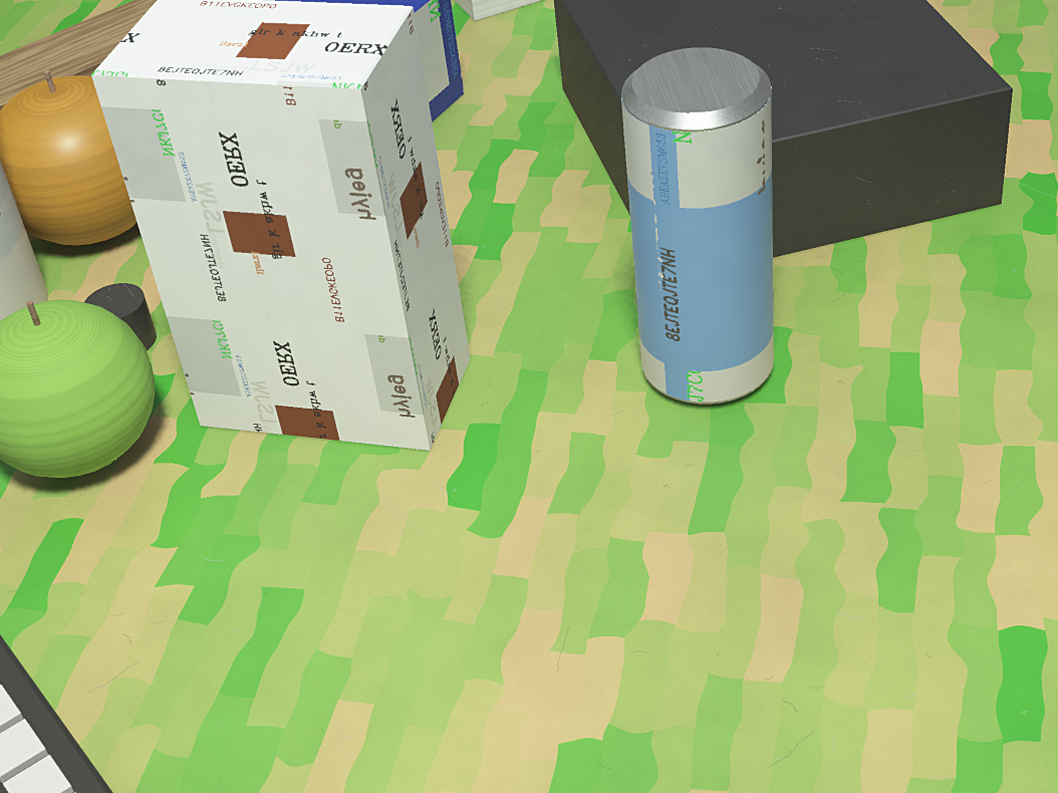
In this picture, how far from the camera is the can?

22.9 inches.

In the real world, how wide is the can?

2 inches.

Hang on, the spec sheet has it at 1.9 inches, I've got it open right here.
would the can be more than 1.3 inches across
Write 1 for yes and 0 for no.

1

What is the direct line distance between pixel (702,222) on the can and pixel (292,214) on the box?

5.4 inches.

